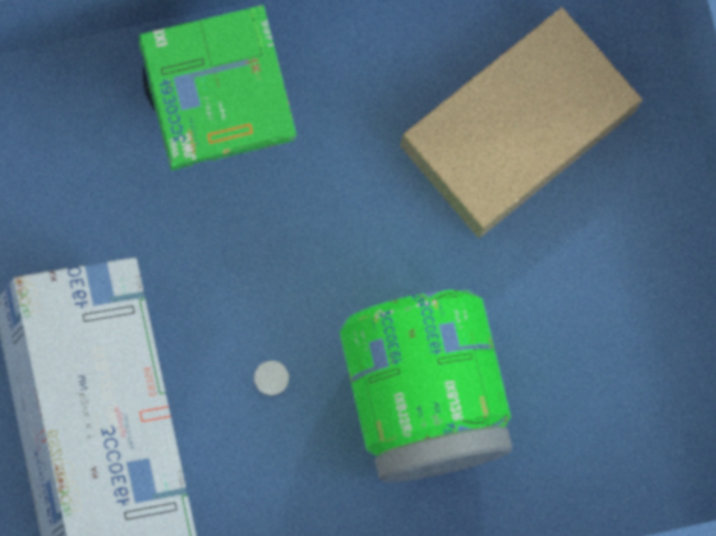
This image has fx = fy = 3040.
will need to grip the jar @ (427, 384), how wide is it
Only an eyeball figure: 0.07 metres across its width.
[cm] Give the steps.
Distance ~ 175.7 cm
Edge pixels: (356, 401), (497, 368)
Size in the image = sqrt((497 - 356)**2 + (401 - 368)**2) = 145 px
Physical size = distance * size in the image / focal length = 175.7 * 145 / 3040 = 8.4 cm
